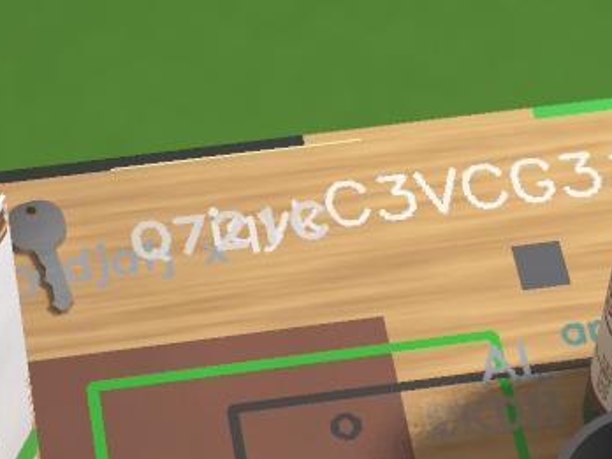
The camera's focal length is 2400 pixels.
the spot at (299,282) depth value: 846 millimeters
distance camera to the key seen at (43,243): 849 millimeters
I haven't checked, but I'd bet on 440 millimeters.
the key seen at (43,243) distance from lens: 849 millimeters
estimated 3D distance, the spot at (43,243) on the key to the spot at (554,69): 1150 millimeters
